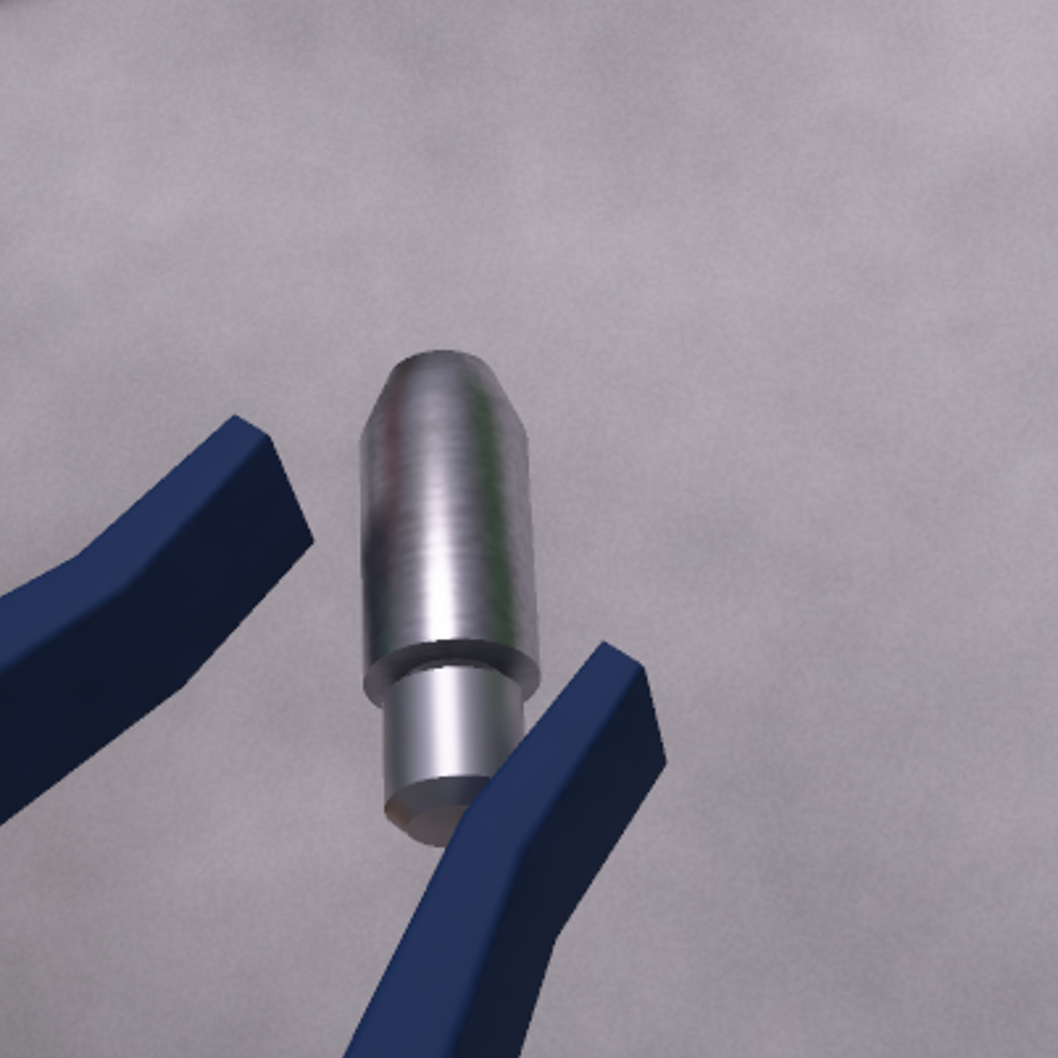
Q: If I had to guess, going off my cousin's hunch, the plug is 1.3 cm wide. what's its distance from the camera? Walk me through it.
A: Real span ≈ 1.5 cm
Opposite edges: (360, 601), (534, 594)
Span in the image = √((534 - 360)² + (601 - 594)²) = 174 px
Focal length ≈ 2530 px
Distance = focal length · real span / span in the image = 2530 · 1.5 / 174 = 21.8 cm
